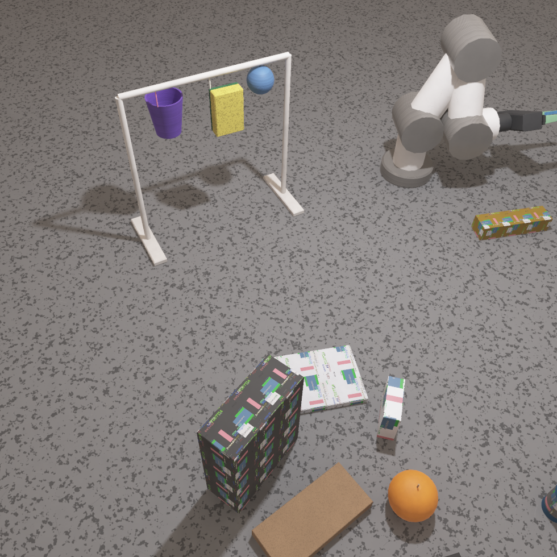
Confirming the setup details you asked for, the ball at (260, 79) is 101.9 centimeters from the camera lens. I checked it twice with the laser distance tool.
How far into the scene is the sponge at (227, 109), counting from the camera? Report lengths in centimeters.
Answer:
102.1 centimeters.
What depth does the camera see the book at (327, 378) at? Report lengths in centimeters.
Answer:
96.8 centimeters.
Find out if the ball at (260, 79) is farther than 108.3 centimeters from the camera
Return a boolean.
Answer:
False
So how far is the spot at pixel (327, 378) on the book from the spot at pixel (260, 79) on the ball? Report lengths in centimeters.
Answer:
54 centimeters.
